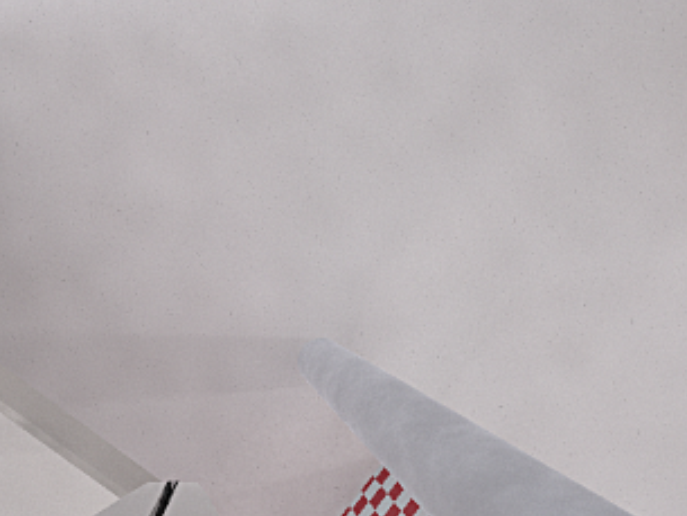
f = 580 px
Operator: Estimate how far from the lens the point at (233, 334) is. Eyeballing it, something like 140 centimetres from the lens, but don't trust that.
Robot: It's roughly 103.6 centimetres from the lens.
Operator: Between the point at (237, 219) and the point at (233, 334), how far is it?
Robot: It comes to 21.2 centimetres.
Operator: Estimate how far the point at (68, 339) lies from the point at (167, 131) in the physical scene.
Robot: My estimate is 41.2 centimetres.
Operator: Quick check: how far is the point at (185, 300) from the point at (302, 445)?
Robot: About 35.1 centimetres apart.
